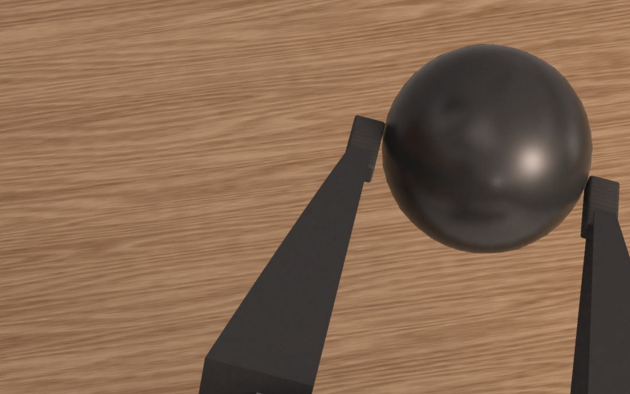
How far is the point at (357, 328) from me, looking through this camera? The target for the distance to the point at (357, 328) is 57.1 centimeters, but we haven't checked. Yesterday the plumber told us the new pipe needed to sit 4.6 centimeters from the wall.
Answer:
201.2 centimeters, roughly.
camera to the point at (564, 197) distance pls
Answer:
42.4 centimeters, roughly.
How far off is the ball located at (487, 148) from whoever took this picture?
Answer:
Looks like 41.2 centimeters.
